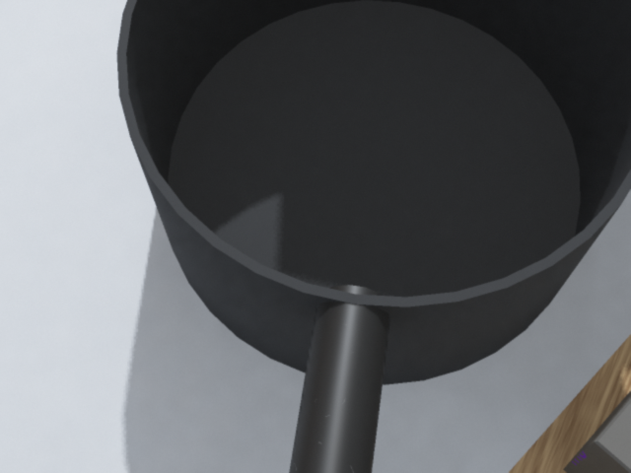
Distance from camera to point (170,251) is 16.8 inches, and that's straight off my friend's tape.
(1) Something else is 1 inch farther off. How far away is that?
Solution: 17.8 inches
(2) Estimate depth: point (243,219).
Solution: About 16.8 inches
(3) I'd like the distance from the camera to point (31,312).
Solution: About 16.4 inches
